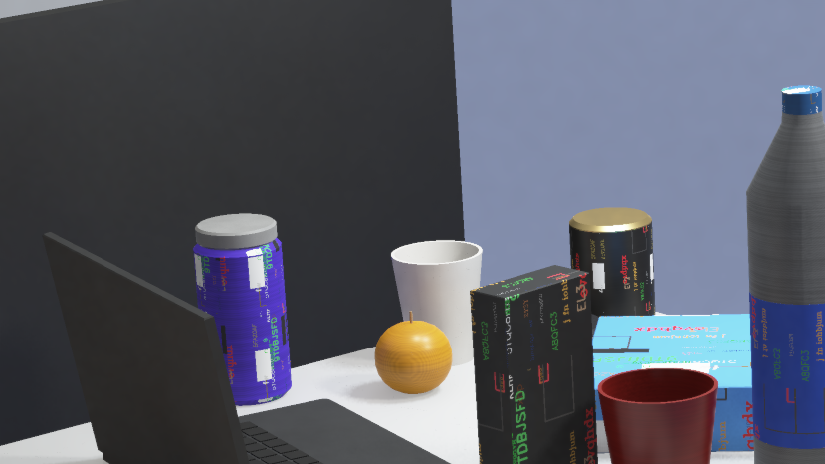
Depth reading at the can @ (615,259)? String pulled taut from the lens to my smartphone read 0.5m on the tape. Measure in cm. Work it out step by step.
True size ≈ 7.3 cm
Endpoints: (571, 263), (653, 260)
Apparent size = √((653 - 571)² + (263 - 260)²) = 82 px
Focal length ≈ 3330 px
Distance from the camera = focal length · true size / apparent size = 3330 · 7.3 / 82 = 296.5 cm
